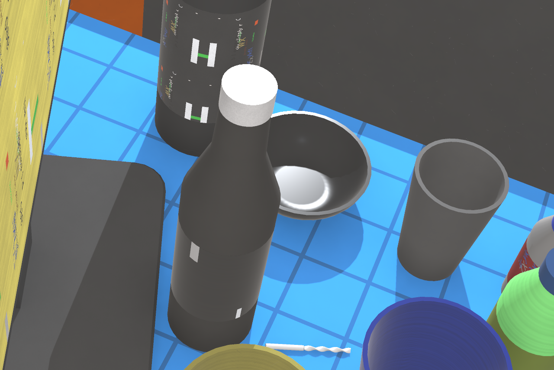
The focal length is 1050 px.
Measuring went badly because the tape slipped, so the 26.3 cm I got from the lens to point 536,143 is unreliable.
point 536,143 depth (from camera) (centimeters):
125.4
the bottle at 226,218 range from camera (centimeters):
60.7
